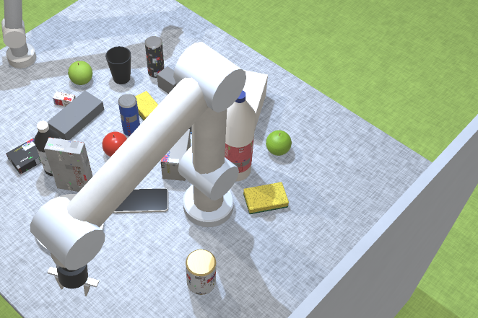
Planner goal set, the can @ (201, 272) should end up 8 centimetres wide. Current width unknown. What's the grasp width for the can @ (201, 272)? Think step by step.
Depth ≈ 157.3 cm
Edges: (186, 272), (215, 272)
Span in pixels = 215 − 186 = 29 px
Focal length ≈ 660 px
Physical span = depth × span in pixels / focal length = 157.3 × 29 / 660 = 6.9 cm
